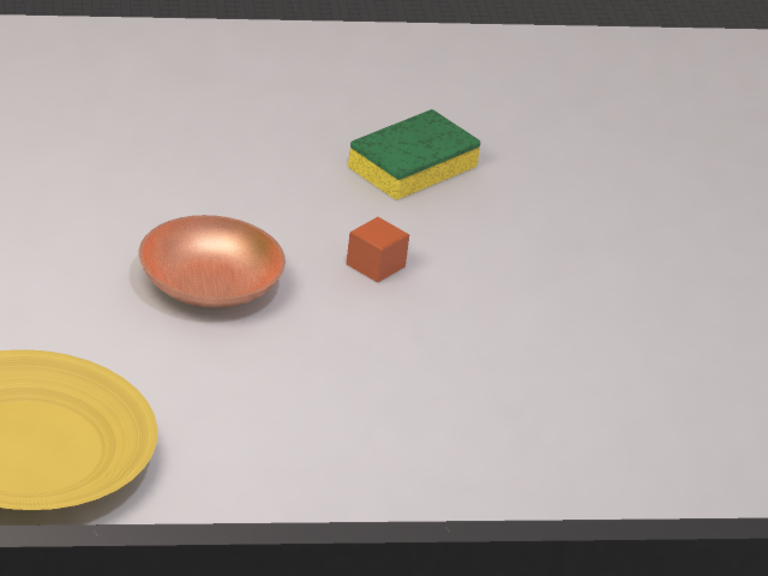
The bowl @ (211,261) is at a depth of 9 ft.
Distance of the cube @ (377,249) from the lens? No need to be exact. 9 ft.
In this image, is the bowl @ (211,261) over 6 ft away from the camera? Yes.
